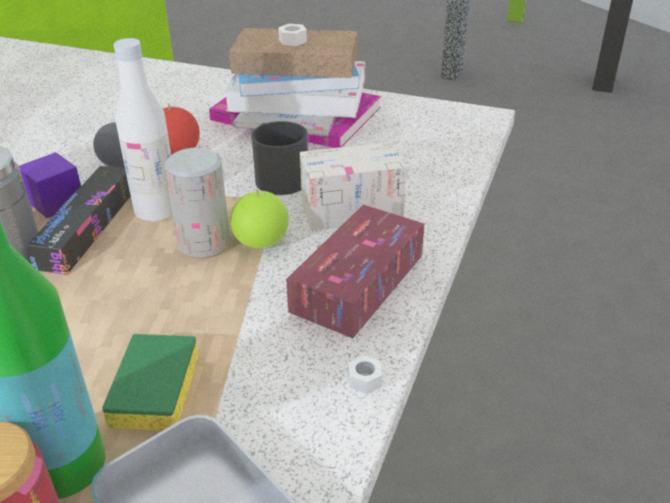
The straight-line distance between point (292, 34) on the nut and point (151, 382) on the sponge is 0.634 metres.
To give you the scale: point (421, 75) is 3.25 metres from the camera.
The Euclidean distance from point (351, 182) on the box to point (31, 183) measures 0.422 metres.
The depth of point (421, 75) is 3.25 metres.
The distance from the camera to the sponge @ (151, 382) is 0.706 metres.
